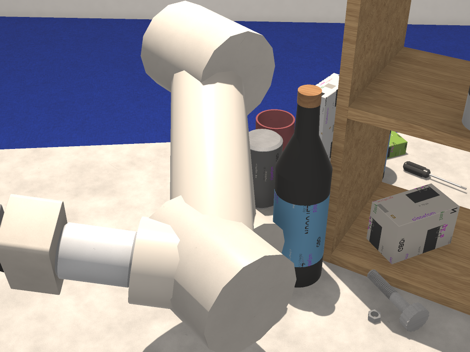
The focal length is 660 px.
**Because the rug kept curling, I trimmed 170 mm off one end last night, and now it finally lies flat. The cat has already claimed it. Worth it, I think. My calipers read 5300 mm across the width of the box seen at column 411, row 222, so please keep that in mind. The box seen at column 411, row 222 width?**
About 95 mm, going by the photo. Is 5300 mm a typo?

